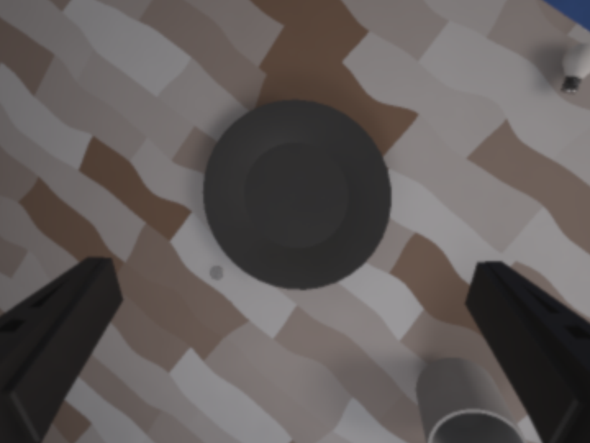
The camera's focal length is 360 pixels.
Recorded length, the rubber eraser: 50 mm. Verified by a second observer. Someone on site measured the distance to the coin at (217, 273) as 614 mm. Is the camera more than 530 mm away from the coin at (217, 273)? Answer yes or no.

Yes

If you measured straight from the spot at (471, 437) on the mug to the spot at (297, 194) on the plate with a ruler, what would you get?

446 mm

